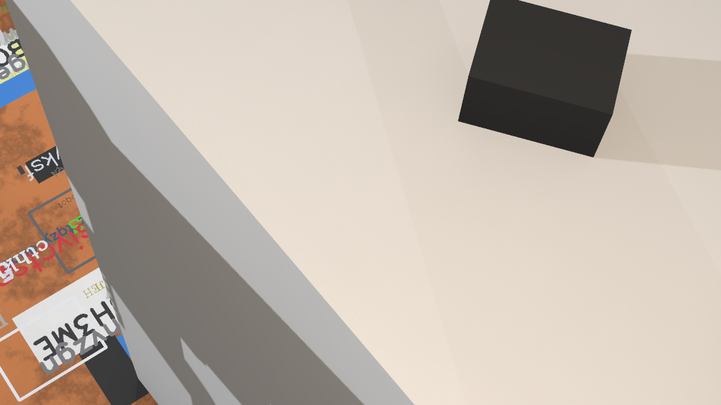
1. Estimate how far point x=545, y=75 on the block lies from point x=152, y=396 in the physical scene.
58.1 centimetres
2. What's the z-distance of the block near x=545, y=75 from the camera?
37 centimetres
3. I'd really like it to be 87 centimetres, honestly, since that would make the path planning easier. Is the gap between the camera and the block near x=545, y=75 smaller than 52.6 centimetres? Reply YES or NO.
YES
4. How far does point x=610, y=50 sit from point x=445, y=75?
5.2 centimetres
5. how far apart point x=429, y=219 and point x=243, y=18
8.7 centimetres
